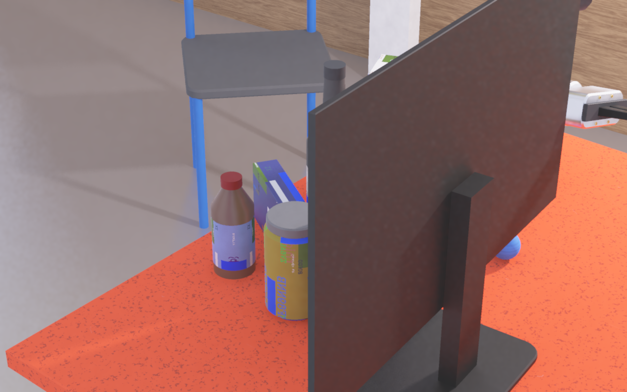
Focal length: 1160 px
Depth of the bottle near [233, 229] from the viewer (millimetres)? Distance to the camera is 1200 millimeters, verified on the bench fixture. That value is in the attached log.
1200 mm
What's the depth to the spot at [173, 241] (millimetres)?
2576 mm
